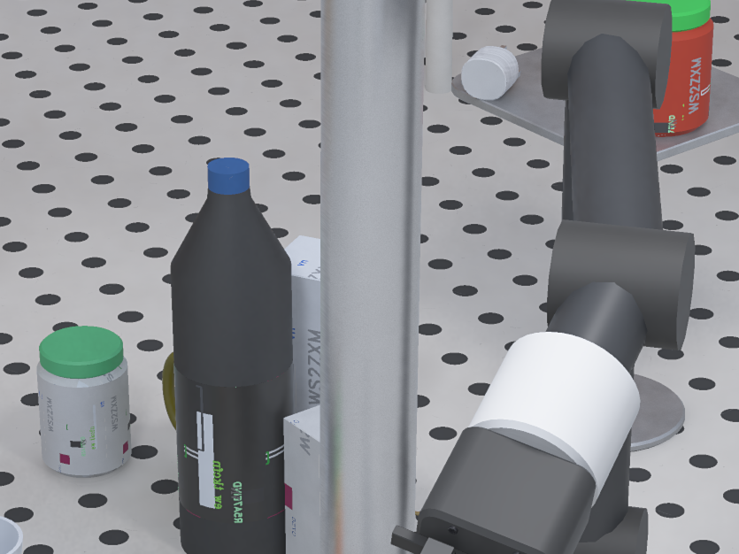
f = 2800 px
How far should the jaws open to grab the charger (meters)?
0.05 metres wide.

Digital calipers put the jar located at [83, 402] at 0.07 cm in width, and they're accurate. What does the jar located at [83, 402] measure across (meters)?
Roughly 0.07 metres. The 0.07 cm figure must have the wrong number or unit.

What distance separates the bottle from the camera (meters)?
Its depth is about 2.02 metres.

